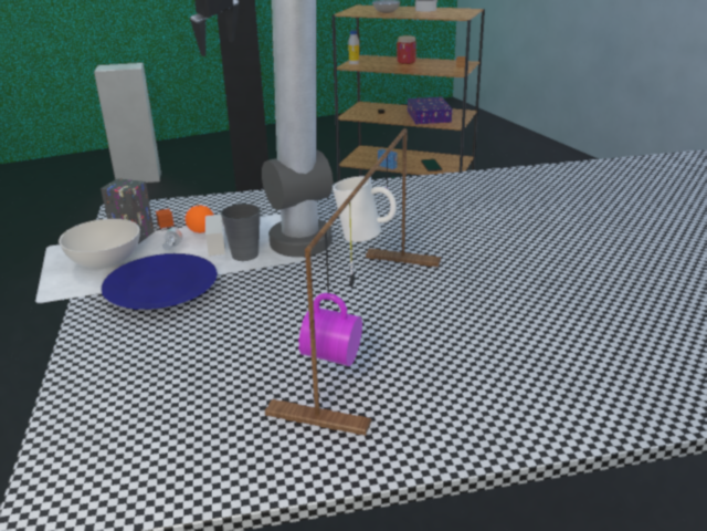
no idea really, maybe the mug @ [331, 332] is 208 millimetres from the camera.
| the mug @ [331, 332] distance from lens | 1001 millimetres |
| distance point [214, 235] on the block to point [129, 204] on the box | 212 millimetres |
